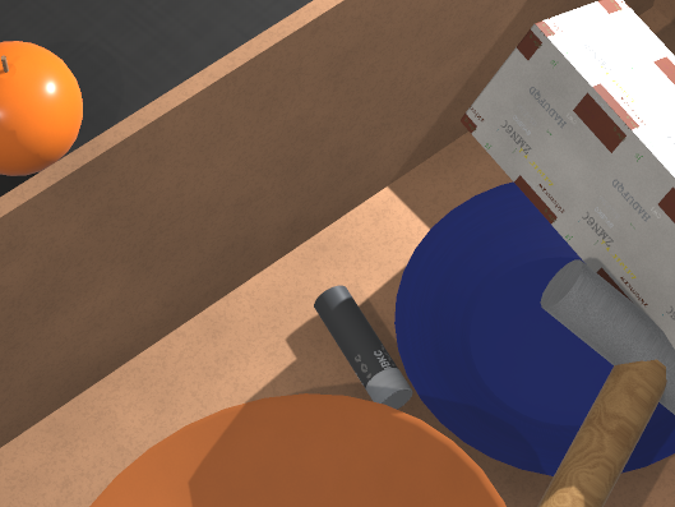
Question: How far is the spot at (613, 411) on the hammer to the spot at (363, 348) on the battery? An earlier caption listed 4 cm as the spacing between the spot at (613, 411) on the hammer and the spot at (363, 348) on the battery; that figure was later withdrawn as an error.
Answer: It comes to 13 cm.

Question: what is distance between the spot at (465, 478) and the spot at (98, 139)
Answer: I'd say 21 cm.

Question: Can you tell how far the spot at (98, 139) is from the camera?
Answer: The spot at (98, 139) sits about 90 cm away.

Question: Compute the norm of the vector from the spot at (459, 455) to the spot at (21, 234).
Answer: Estimated: 21 cm.

